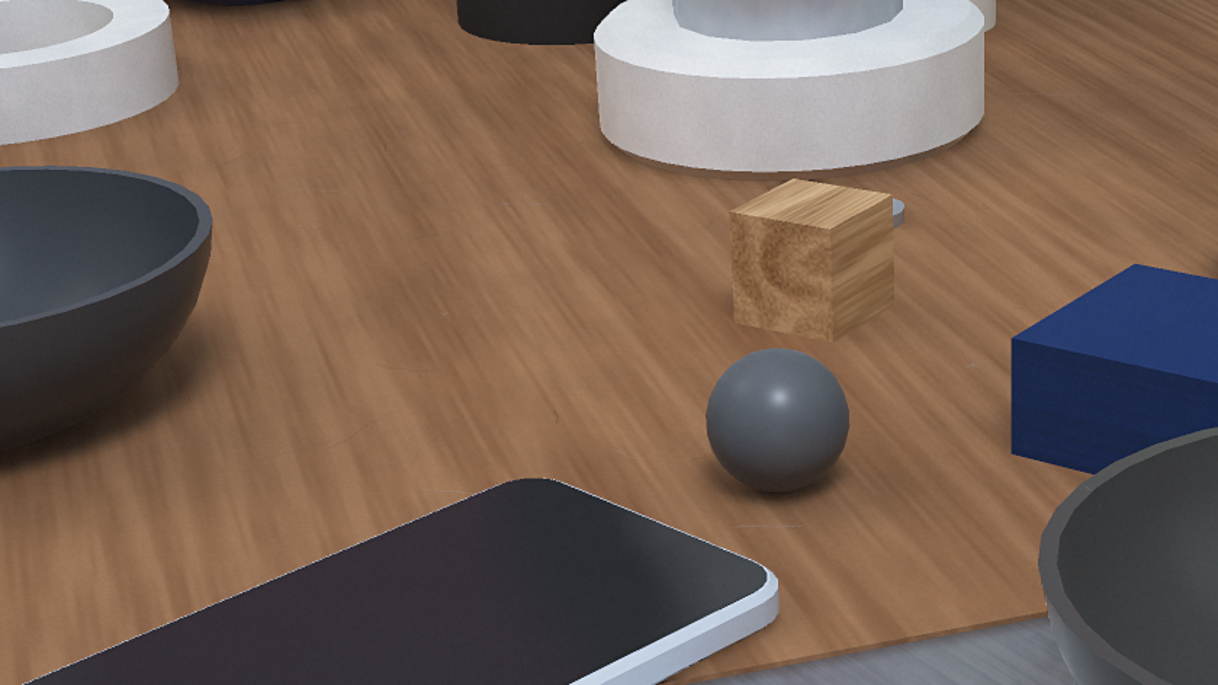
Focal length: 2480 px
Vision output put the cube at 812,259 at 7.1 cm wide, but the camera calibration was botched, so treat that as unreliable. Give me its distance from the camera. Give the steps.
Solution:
True span ≈ 3.9 cm
Opposite edges: (732, 260), (893, 260)
Apparent span = 893 - 732 = 161 px
Distance from the camera = focal length * true span / apparent span = 2480 * 3.9 / 161 = 60.1 cm
